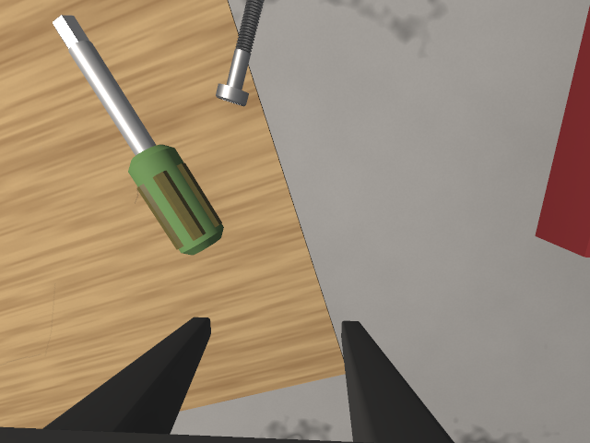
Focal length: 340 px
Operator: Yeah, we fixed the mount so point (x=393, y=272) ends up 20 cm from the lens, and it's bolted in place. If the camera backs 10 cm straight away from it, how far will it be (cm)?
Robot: 30
